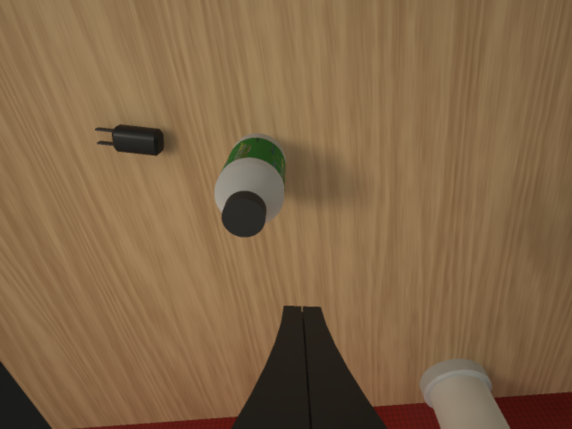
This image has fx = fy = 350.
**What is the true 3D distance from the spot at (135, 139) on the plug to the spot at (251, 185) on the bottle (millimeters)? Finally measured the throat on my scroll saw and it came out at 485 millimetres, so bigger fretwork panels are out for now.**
136

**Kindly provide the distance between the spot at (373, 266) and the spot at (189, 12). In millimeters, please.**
309

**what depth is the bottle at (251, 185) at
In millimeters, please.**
248

